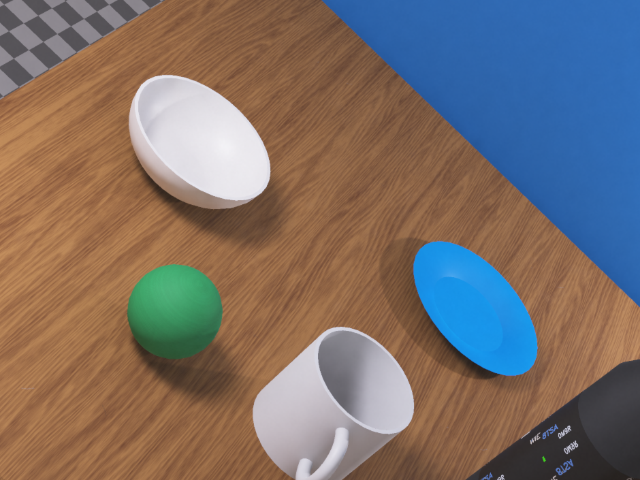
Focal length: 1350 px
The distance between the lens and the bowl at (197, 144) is 1.136 metres.
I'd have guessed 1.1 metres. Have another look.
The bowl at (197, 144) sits 1.136 metres from the camera.
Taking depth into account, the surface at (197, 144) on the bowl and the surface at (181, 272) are 0.228 metres apart.
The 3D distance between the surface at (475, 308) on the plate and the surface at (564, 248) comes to 0.229 metres.
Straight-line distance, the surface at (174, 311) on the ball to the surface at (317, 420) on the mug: 0.126 metres.
